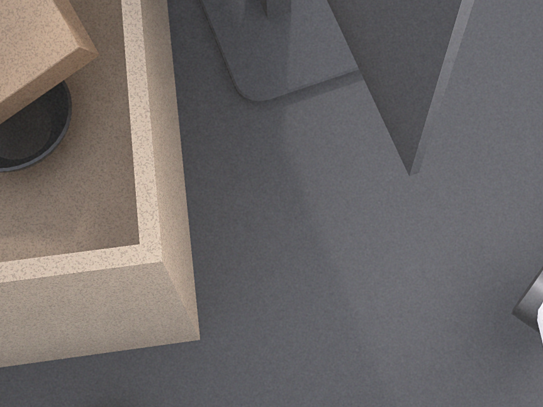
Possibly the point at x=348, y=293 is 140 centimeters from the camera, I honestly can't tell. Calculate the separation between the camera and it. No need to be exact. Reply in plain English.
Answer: Estimated at 76 centimeters.
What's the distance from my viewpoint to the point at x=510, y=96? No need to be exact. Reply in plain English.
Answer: Around 83 centimeters.
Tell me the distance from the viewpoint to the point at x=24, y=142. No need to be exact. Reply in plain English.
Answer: The depth is 81 centimeters.
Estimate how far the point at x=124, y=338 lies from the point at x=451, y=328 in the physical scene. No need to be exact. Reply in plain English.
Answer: Around 28 centimeters.
